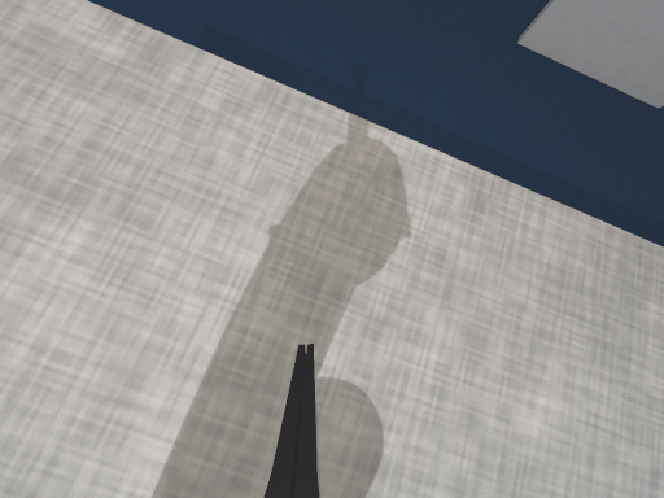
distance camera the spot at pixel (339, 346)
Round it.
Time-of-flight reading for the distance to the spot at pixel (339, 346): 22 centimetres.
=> 22 centimetres
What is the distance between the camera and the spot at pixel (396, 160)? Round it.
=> About 26 centimetres
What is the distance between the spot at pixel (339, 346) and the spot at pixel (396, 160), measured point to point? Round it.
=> About 16 centimetres
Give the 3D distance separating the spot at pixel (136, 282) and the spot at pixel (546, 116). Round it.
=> About 185 centimetres
